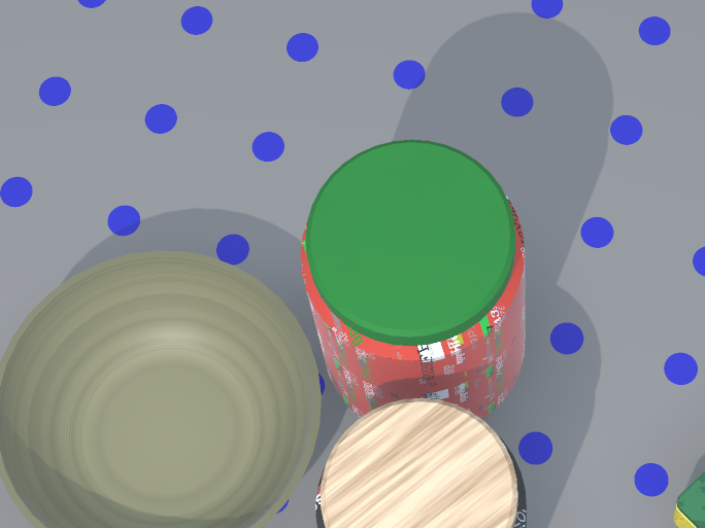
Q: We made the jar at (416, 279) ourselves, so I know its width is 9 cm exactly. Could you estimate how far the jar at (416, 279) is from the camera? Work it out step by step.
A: Physical size = 9.0 cm (your figure)
Edge pixels: (303, 279), (524, 279)
Apparent size = 524 − 303 = 221 px
Focal length ≈ 2440 px
Depth = focal length × physical size / apparent size = 2440 × 9.0 / 221 = 99.4 cm
